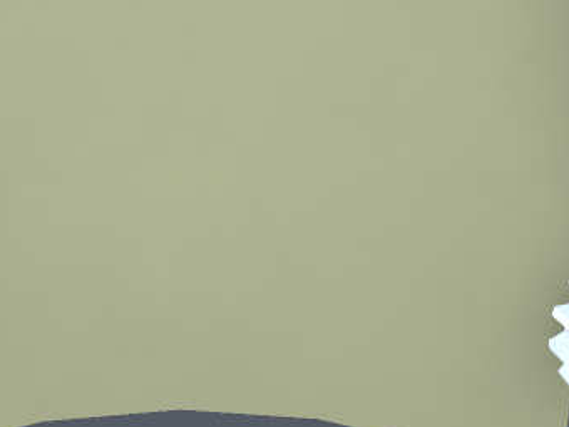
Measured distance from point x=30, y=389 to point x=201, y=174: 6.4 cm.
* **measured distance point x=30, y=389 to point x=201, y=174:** 6.4 cm
